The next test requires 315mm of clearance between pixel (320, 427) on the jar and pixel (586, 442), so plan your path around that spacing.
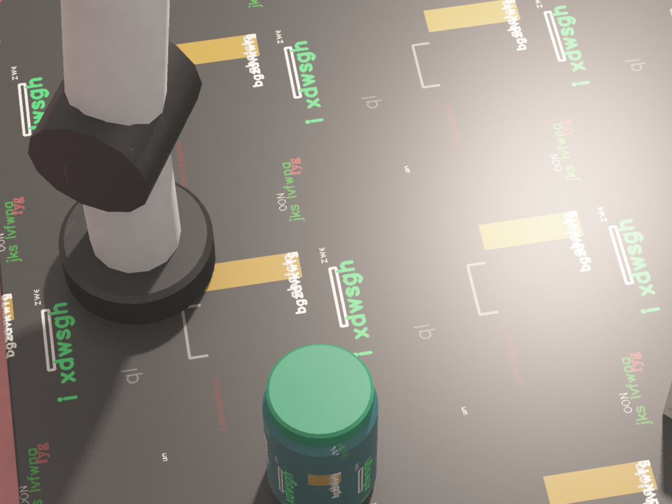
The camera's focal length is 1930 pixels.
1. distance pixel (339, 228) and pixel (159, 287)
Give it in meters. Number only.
0.145
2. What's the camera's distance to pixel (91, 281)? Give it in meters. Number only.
1.301
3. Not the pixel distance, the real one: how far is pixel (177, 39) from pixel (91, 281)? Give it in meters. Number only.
0.246
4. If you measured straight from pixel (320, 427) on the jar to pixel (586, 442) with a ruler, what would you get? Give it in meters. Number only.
0.213
